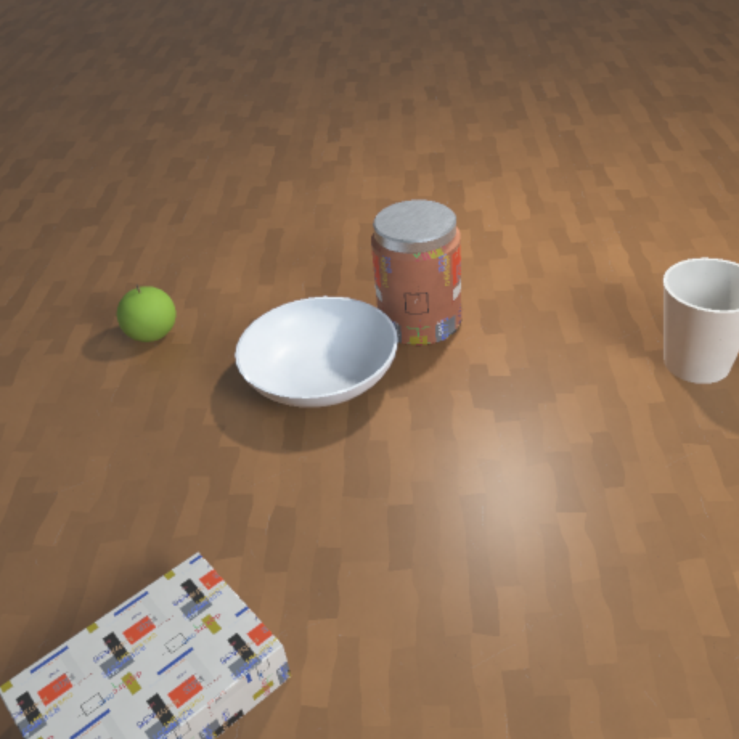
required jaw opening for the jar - 8.4 centimeters
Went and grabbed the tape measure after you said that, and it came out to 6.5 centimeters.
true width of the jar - 6.5 centimeters
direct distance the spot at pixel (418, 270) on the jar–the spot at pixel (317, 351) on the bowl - 11.1 centimeters
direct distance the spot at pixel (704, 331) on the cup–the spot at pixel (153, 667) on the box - 40.7 centimeters
